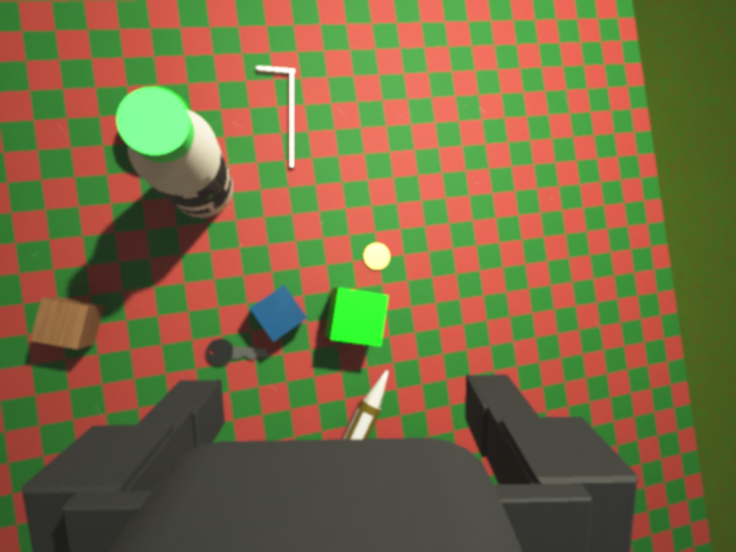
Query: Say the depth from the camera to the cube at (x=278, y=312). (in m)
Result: The camera is 0.305 meters from the cube at (x=278, y=312).
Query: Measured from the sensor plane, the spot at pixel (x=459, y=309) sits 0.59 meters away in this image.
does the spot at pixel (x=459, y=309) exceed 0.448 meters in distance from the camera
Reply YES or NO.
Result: YES.
